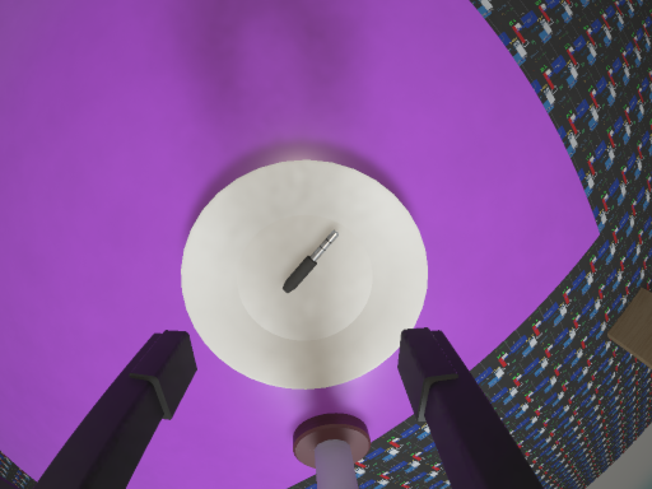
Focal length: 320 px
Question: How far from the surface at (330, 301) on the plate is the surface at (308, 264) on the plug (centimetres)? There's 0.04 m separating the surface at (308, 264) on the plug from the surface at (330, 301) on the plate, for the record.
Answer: 4

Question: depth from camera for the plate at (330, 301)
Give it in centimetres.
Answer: 25.1

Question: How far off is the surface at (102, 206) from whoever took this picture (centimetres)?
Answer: 21.7

